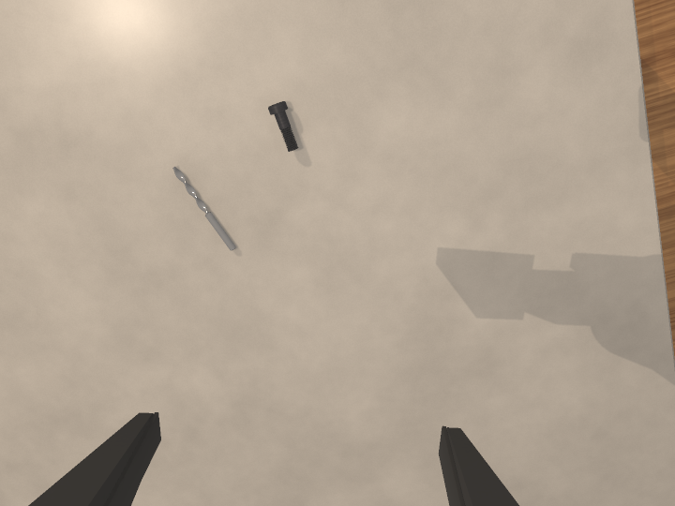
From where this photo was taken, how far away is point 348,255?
39.6cm
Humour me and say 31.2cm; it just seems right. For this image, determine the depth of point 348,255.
39.6cm
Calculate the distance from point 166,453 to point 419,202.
30cm
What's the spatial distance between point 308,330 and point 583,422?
24.4cm
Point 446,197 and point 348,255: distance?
8.2cm
